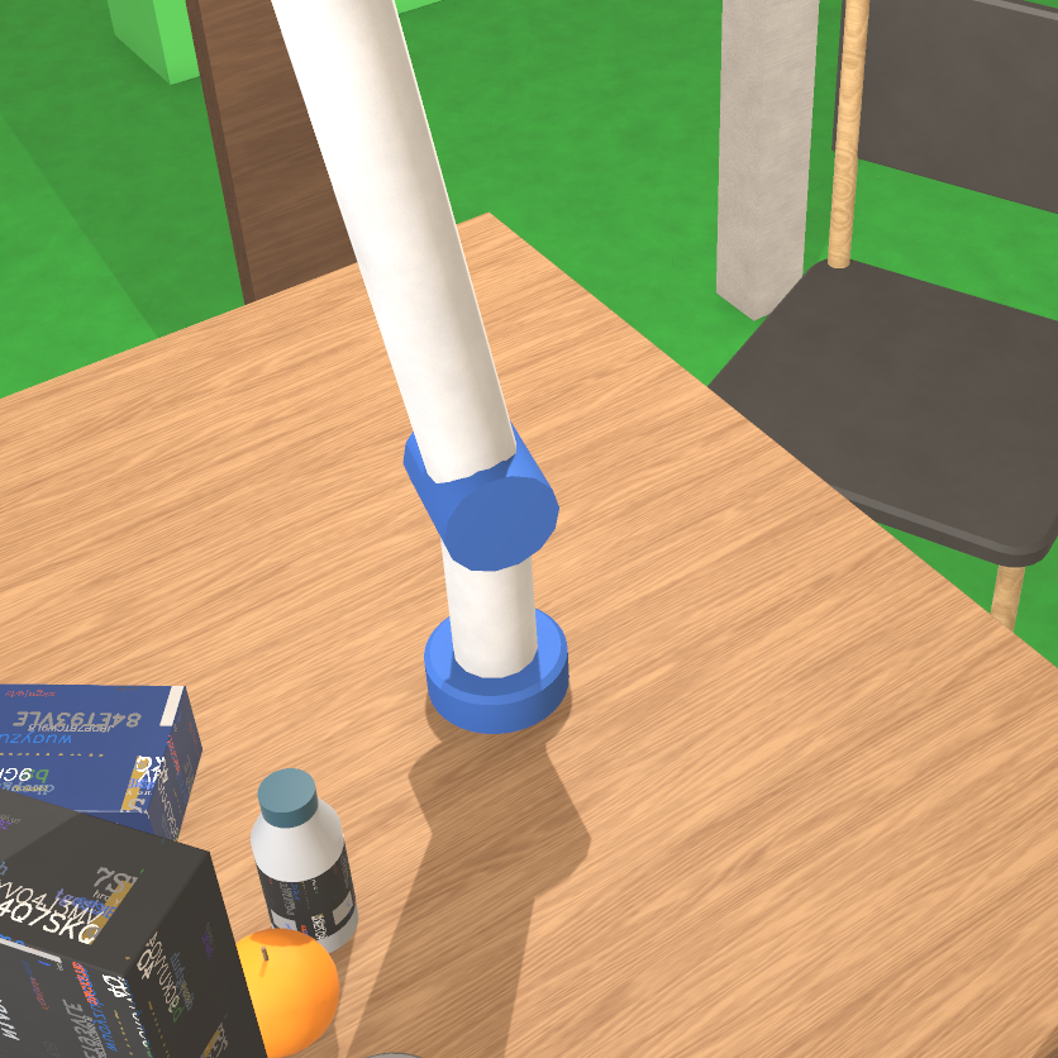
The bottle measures 4.7 centimetres across.
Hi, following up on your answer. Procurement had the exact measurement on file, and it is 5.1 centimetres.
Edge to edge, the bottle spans 5.1 centimetres.
